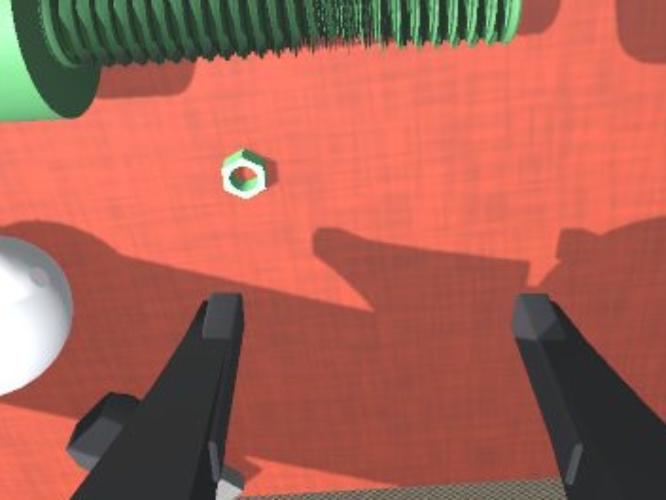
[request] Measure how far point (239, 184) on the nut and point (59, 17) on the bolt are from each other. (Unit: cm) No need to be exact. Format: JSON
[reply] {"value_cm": 6}
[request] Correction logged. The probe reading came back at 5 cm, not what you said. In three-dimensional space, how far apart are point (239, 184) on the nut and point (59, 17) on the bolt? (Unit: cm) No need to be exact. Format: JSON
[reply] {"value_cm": 5}
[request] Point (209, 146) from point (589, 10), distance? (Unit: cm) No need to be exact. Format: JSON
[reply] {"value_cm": 7}
